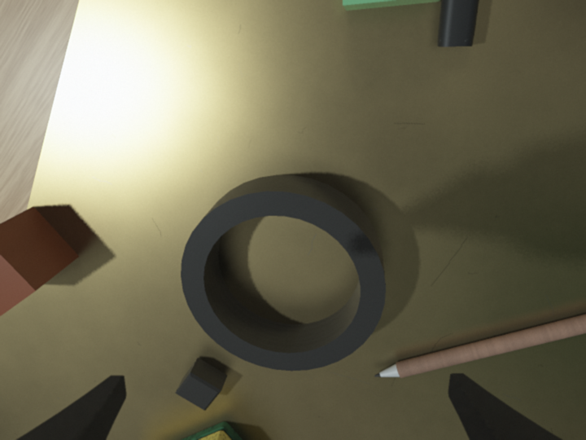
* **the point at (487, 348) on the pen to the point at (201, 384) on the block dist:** 15.9 centimetres
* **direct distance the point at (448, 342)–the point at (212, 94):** 17.6 centimetres
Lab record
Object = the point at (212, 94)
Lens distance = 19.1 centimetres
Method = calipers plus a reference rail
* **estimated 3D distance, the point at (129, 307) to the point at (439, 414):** 18.5 centimetres
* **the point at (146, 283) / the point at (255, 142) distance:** 10.2 centimetres
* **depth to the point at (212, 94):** 19.1 centimetres
